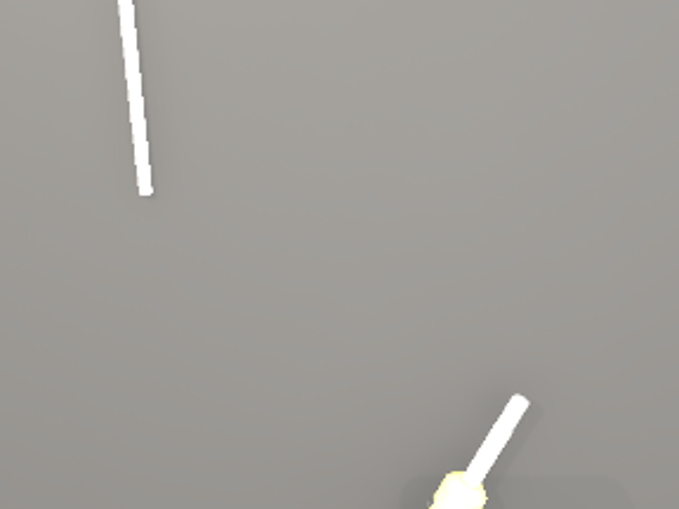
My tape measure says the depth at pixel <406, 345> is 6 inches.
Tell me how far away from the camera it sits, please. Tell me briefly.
The answer is 6 inches.
